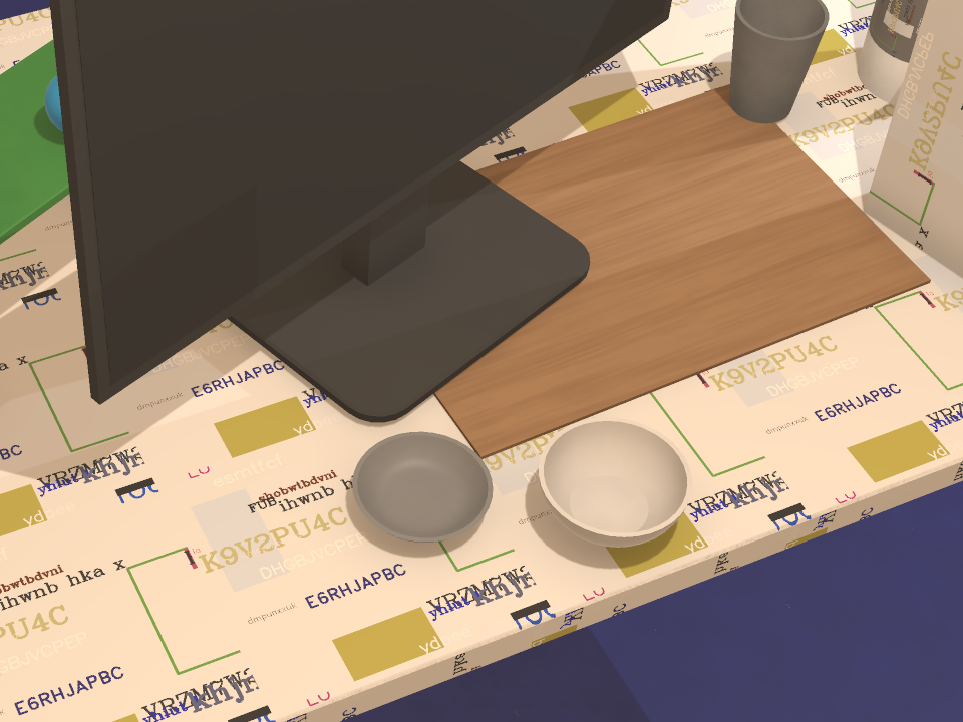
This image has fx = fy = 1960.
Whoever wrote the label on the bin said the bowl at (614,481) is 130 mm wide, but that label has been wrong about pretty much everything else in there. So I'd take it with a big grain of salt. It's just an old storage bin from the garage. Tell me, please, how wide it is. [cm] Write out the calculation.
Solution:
Depth ≈ 117.8 cm
Opposite edges: (540, 482), (691, 482)
Apparent size = 691 - 540 = 151 px
Actual size = depth * apparent size / focal length = 117.8 * 151 / 1960 = 9.1 cm
